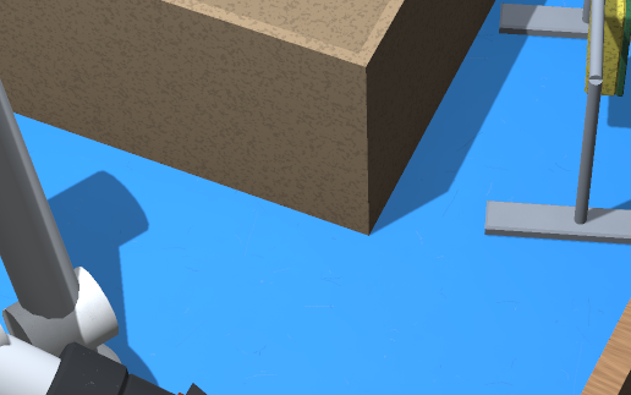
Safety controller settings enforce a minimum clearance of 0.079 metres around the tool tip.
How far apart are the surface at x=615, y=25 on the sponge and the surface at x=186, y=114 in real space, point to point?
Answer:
0.4 metres
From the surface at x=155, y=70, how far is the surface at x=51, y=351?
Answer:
0.3 metres
